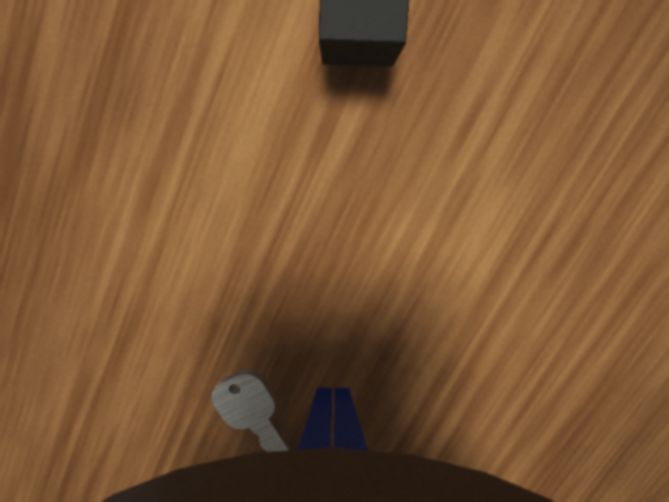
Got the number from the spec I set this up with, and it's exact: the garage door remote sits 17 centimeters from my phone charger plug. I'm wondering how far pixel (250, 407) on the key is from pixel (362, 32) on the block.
About 11.8 centimeters.
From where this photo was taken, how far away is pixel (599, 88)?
About 10 centimeters.
